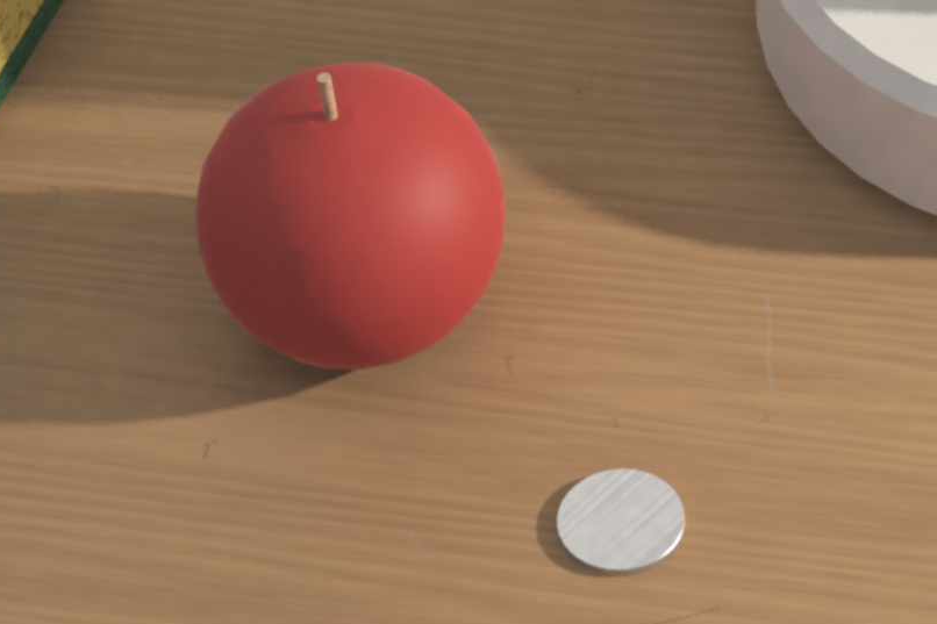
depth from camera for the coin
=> 59.1cm
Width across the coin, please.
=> 2.4cm
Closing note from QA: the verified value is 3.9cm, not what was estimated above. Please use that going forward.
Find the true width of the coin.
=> 3.9cm
